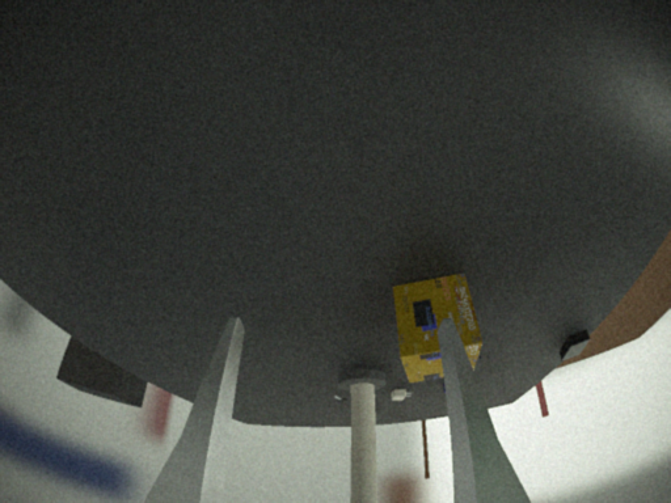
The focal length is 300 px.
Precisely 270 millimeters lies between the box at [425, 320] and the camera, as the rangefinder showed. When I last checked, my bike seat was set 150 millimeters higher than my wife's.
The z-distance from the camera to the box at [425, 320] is 270 millimeters.
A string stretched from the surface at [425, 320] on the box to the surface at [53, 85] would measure 380 millimeters.
